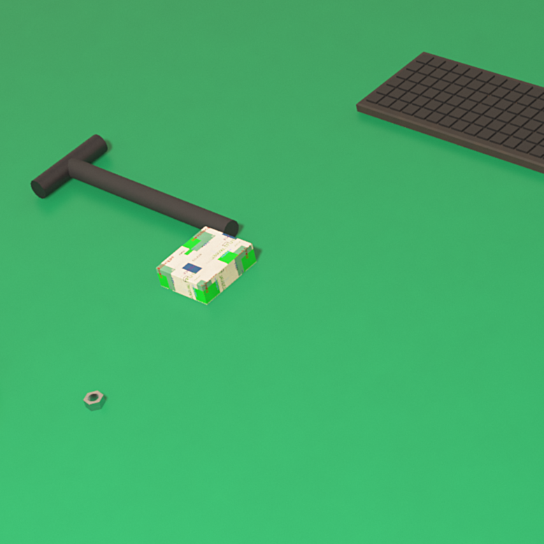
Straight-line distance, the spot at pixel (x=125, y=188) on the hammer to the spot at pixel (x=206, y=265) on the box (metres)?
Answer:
0.21 metres
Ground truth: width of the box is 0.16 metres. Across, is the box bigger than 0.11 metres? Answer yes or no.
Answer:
yes
